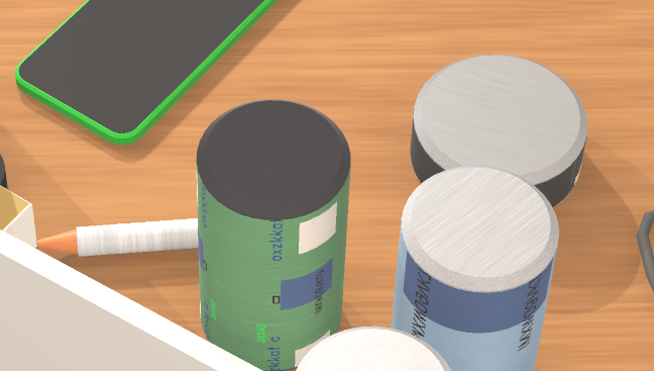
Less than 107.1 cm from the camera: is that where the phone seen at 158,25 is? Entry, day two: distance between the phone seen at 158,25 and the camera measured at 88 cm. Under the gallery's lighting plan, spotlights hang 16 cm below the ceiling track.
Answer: yes
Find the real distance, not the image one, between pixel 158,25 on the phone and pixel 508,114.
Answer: It comes to 15.1 cm.
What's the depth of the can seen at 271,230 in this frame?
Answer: That's 71.6 cm.
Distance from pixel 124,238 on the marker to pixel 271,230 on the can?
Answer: 10.8 cm
